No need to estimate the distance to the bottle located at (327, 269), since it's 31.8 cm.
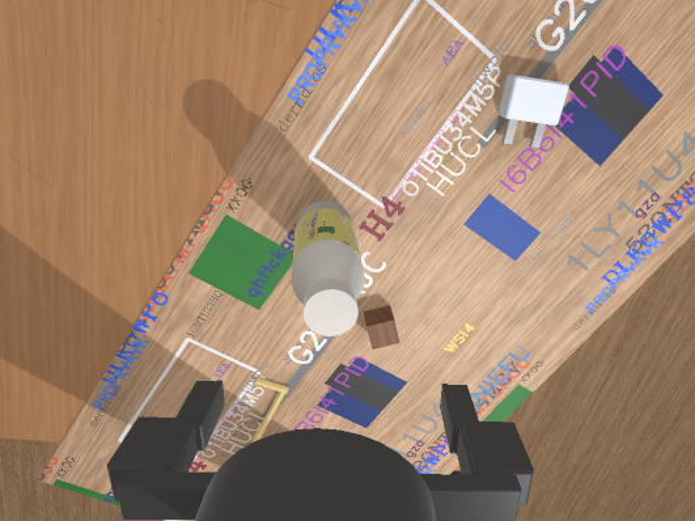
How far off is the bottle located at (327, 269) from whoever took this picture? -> 31.8 cm
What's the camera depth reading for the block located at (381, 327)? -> 45.1 cm
